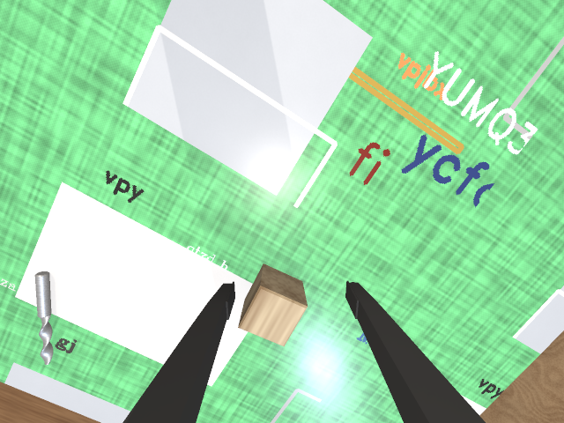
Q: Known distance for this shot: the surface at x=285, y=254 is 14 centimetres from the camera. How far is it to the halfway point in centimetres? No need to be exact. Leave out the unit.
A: 7
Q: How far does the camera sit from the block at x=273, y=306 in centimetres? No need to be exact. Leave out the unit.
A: 12
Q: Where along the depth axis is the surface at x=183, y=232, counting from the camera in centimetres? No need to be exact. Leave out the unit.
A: 14
